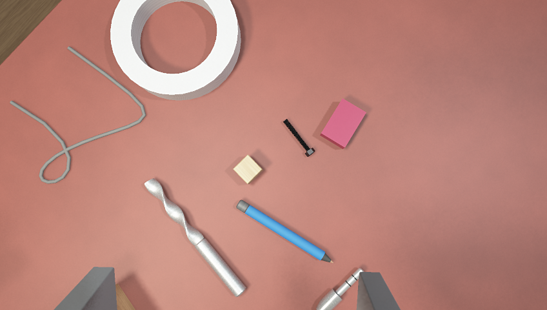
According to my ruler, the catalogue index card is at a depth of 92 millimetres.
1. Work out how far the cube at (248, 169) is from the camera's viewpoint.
The camera is 367 millimetres from the cube at (248, 169).
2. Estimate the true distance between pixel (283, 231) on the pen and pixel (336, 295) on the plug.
Roughly 69 millimetres in a straight line.
